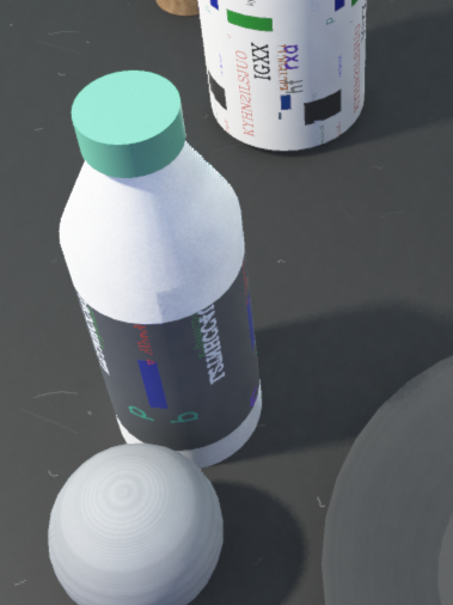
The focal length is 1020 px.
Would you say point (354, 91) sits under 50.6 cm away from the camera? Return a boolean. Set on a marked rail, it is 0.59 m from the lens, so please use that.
false
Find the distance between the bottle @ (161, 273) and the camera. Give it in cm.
37.7 cm from the camera.
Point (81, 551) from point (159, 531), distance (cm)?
3.1 cm
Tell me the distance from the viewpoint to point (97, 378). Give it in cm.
The camera is 52.6 cm from point (97, 378).
